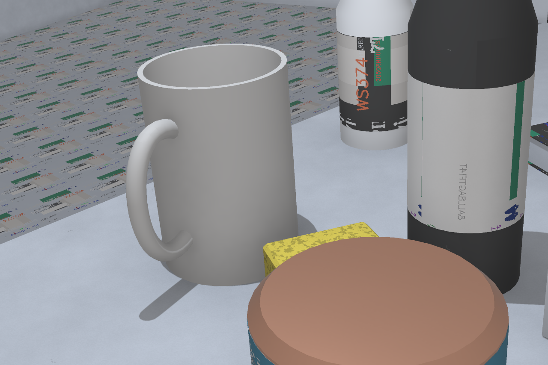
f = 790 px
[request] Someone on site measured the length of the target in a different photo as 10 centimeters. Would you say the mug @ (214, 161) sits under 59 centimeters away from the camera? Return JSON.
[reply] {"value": true}
